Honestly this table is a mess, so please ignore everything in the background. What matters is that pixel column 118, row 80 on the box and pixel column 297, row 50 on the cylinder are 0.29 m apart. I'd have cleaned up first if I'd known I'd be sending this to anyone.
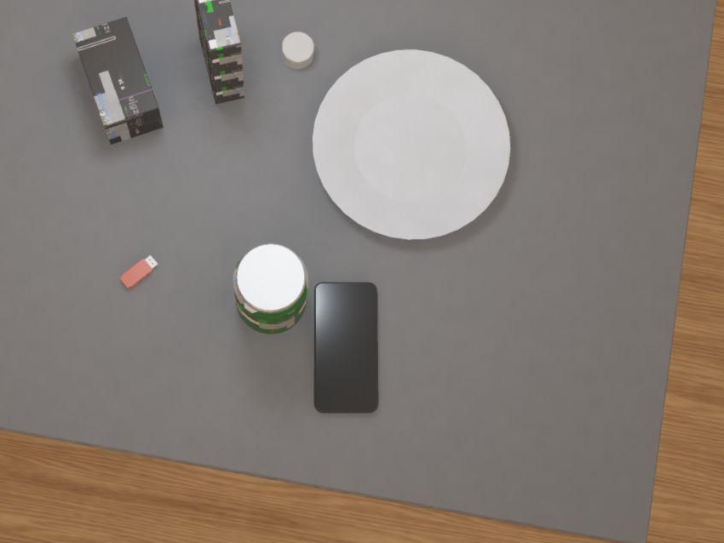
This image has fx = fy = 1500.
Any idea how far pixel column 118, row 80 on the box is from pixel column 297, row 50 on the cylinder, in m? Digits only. 0.29
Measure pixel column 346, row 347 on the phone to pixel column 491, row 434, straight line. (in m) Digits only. 0.26
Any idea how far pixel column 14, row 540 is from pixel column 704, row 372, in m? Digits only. 1.47
